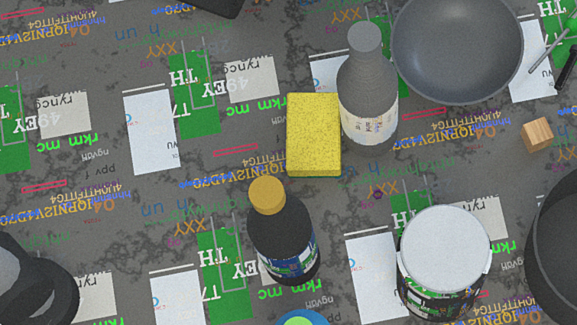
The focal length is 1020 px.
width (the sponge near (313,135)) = 0.06 m.
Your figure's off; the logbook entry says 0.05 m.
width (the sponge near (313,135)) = 0.05 m.
